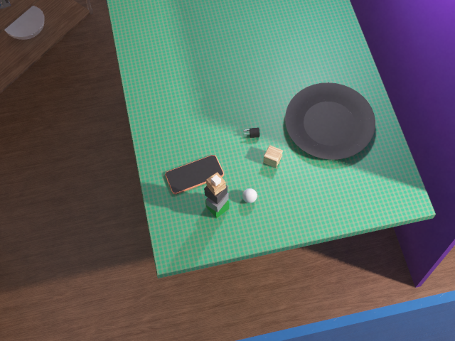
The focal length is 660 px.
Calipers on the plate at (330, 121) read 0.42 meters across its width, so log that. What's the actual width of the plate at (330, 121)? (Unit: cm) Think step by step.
Actual span = 42.0 cm (from the question)
Answer: 42.0 cm
